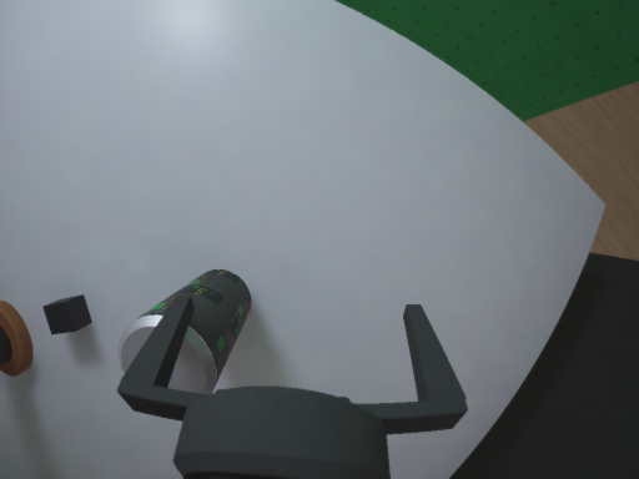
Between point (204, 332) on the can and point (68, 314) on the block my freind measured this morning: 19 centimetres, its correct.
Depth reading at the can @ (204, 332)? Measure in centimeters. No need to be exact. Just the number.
14
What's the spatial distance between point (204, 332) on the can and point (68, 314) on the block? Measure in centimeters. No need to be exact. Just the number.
19
